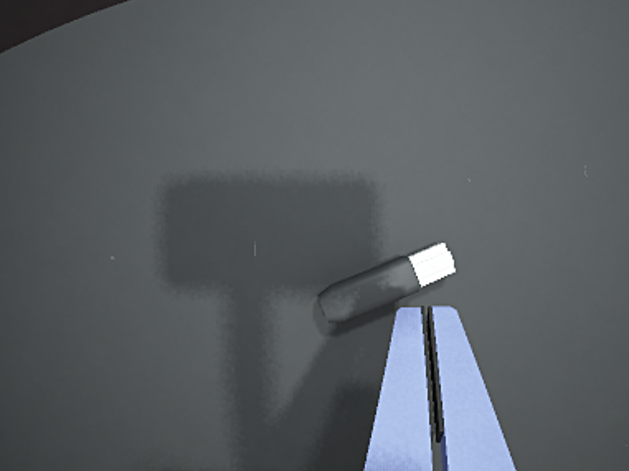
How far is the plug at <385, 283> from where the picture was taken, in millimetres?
Close to 138 millimetres.

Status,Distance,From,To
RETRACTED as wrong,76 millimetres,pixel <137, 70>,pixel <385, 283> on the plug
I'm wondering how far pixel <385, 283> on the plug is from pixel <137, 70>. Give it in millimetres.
The distance is about 140 millimetres.

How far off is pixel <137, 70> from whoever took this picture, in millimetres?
157 millimetres.

